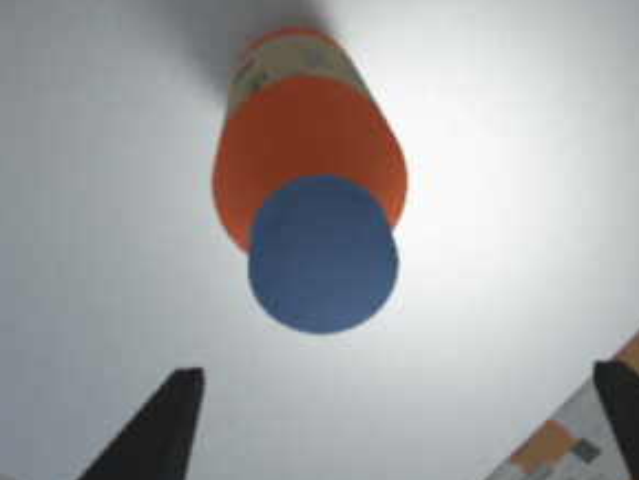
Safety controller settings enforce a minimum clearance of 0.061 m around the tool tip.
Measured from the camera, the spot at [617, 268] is 0.336 m away.
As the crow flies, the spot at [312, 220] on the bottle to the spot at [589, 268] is 0.226 m.
